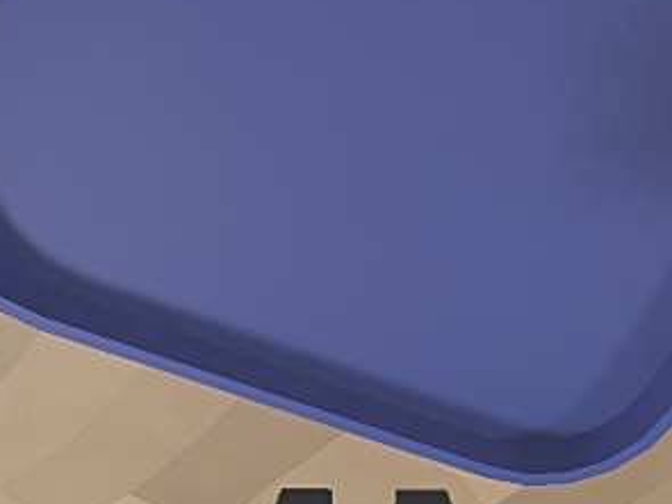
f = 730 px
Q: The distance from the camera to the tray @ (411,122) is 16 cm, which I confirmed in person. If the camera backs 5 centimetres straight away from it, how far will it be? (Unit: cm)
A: 21 centimetres.
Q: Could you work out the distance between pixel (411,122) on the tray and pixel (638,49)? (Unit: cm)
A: About 4.9 centimetres.
